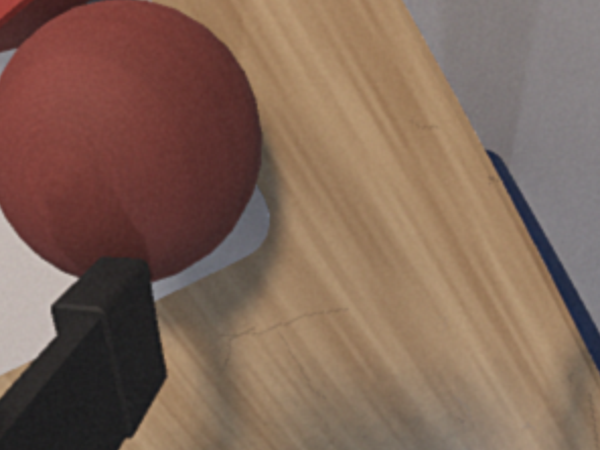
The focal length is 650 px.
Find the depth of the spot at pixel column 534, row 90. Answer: That's 0.943m.
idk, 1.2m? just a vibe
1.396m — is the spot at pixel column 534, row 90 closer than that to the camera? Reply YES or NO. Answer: YES
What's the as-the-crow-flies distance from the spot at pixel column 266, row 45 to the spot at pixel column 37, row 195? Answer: About 0.066m apart.
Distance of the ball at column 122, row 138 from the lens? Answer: I'd say 0.099m.
